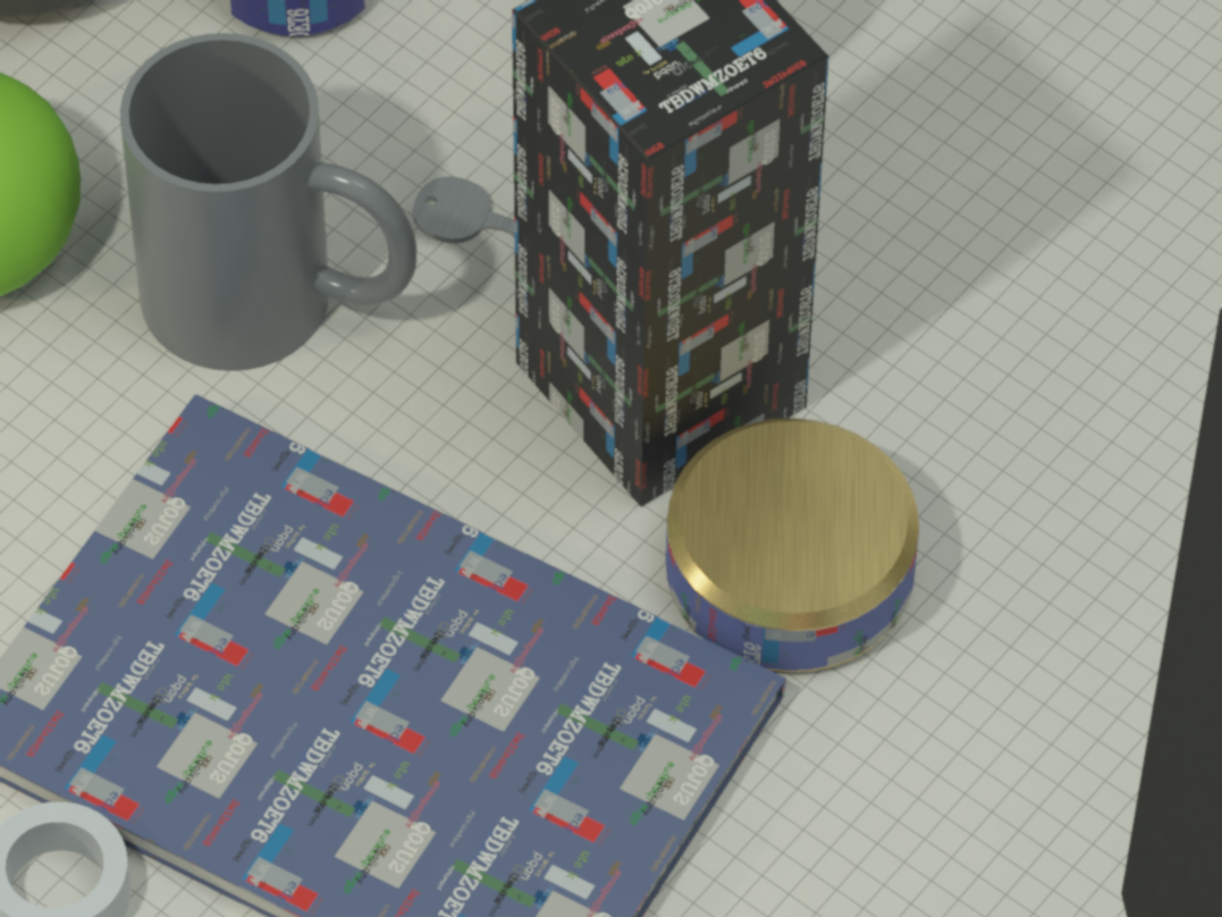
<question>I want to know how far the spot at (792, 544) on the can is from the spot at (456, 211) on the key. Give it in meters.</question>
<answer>0.2 metres</answer>
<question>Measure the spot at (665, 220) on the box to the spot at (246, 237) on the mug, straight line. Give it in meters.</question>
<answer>0.17 metres</answer>
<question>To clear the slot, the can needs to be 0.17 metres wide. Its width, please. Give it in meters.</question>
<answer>0.08 metres</answer>
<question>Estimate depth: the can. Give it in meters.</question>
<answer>1.89 metres</answer>
